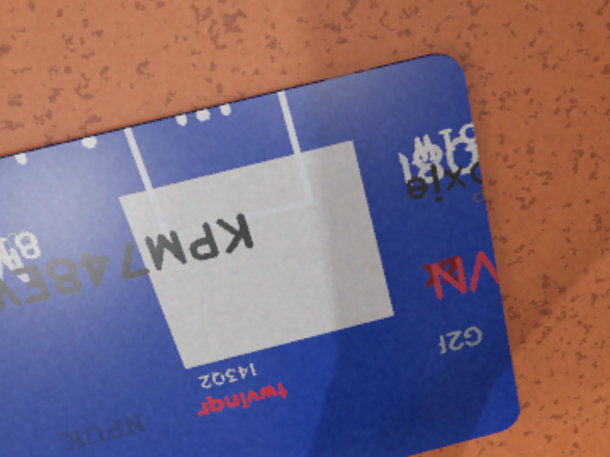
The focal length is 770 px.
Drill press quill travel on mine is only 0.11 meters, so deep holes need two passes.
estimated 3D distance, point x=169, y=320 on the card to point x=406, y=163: 0.034 meters
